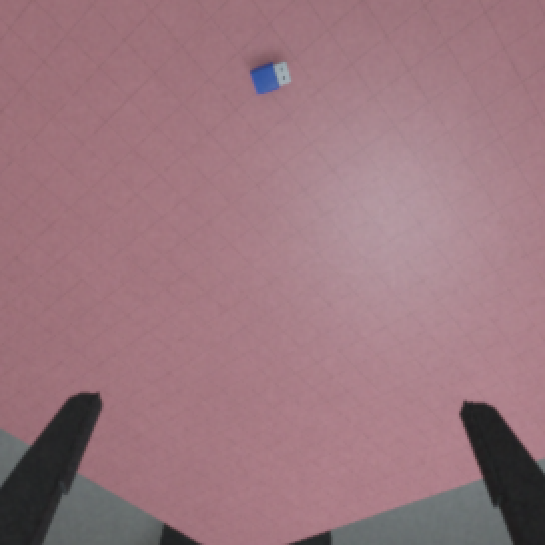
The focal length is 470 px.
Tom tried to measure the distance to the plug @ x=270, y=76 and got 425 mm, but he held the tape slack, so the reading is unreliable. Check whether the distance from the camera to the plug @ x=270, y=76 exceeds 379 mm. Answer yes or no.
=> No.
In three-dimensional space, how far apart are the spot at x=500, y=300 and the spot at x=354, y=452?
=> The Euclidean distance from the spot at x=500, y=300 to the spot at x=354, y=452 measures 274 mm.
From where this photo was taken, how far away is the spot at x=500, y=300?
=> The z-distance from the camera to the spot at x=500, y=300 is 445 mm.
